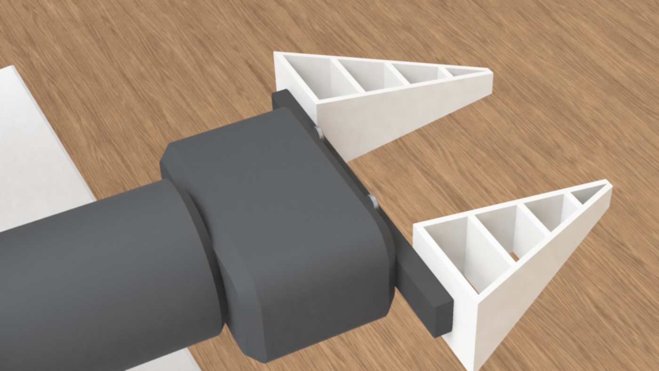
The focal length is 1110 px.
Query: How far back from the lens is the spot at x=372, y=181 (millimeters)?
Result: 1751
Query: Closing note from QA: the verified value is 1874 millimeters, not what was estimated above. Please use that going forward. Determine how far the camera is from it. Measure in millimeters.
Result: 1874
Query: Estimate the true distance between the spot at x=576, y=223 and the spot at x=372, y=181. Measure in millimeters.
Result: 1552
